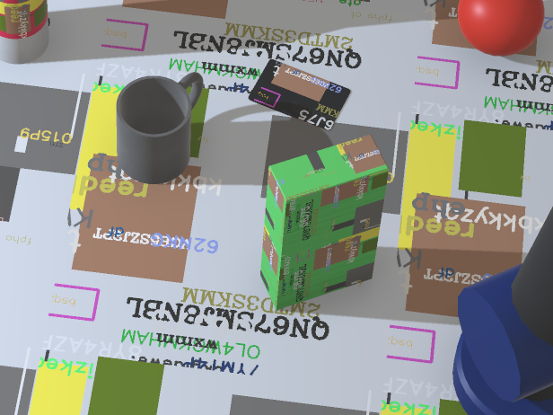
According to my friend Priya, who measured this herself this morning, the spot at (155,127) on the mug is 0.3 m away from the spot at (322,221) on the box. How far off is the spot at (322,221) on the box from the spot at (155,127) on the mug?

Straight line: 0.3 m.

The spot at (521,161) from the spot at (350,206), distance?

I get 0.3 m.

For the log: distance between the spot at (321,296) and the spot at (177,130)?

0.23 m

